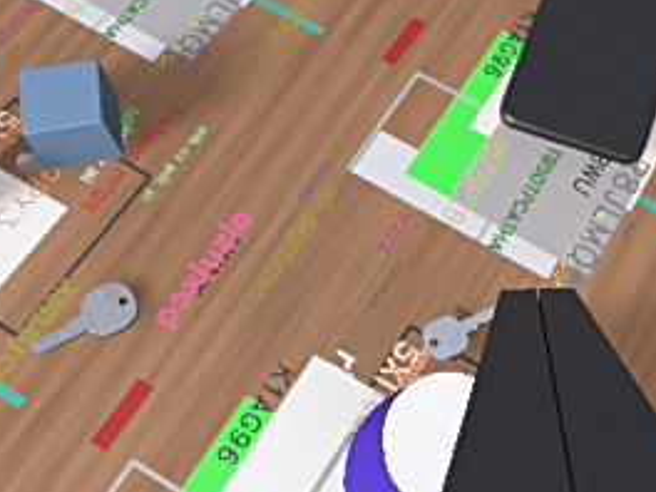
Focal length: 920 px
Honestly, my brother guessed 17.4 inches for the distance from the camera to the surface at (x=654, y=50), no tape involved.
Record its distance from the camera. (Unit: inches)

About 17.8 inches.

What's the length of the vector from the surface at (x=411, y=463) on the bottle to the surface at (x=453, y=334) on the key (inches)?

About 7.8 inches.

